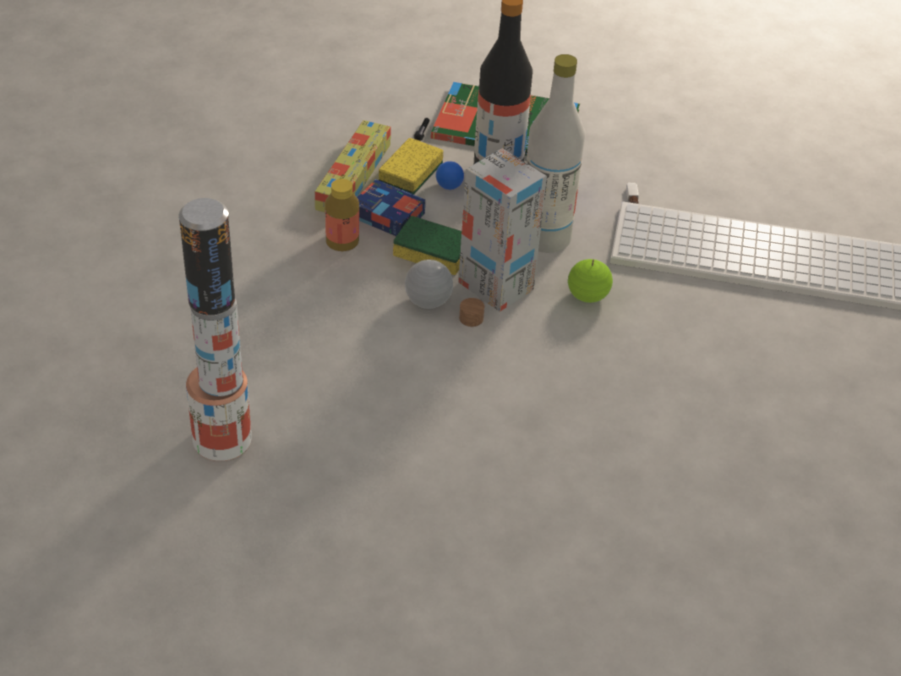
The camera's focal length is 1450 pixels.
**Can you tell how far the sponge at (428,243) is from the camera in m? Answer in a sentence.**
Along the camera's viewing axis, the sponge at (428,243) is 2.05 metres out.

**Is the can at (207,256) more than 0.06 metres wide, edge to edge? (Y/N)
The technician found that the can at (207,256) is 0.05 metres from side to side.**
N

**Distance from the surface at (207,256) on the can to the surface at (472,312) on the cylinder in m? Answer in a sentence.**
A straight line from the surface at (472,312) on the cylinder to the surface at (207,256) on the can would be 0.49 metres long.

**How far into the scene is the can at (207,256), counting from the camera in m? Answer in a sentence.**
The distance between the lens and the can at (207,256) is 1.52 metres.

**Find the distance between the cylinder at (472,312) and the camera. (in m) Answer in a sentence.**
In camera coordinates, the cylinder at (472,312) has a depth of 1.91 metres.

